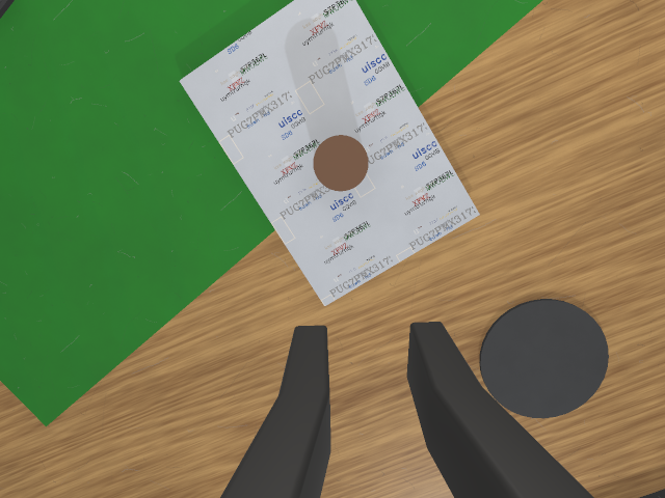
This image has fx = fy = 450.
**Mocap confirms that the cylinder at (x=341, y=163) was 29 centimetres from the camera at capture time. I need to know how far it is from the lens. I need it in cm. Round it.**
29 centimetres

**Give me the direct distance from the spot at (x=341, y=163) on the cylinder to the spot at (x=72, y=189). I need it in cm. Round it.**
approx. 23 centimetres

